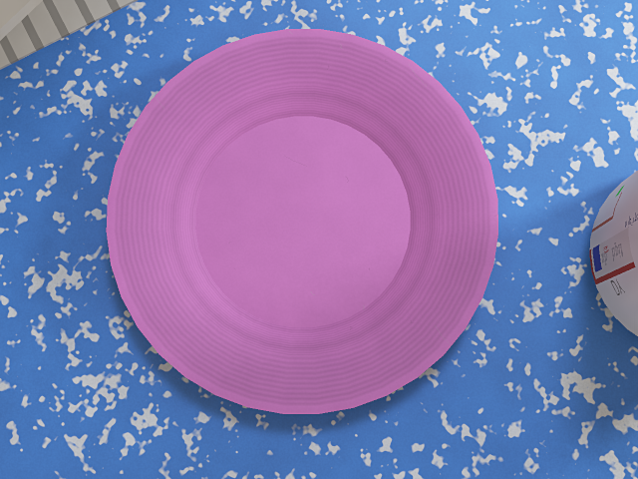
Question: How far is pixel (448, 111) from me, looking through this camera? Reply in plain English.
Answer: Estimated at 39.6 centimeters.

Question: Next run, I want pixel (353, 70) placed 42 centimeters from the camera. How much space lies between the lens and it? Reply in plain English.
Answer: Maybe 40.2 centimeters.

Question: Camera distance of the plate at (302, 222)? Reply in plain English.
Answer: Somewhere near 39.9 centimeters.

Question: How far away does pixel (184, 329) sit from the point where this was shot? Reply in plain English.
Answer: The camera is 38.4 centimeters from pixel (184, 329).

